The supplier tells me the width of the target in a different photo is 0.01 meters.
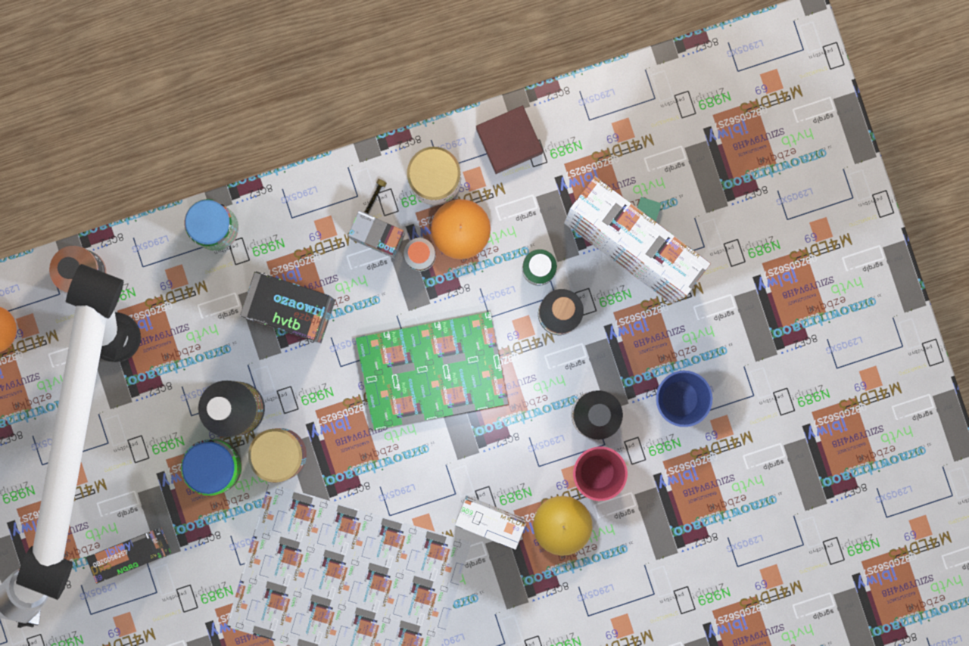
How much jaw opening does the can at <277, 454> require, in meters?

0.08 meters

